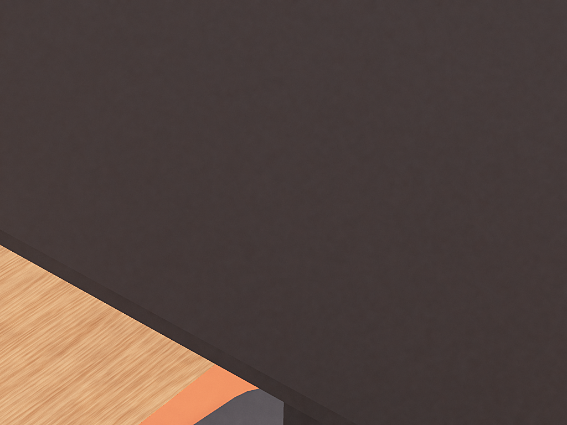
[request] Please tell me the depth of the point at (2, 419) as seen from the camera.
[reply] 1.982 m.
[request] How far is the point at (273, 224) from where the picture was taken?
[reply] 0.74 m.
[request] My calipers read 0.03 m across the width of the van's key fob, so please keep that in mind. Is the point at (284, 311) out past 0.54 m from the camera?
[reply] Yes.
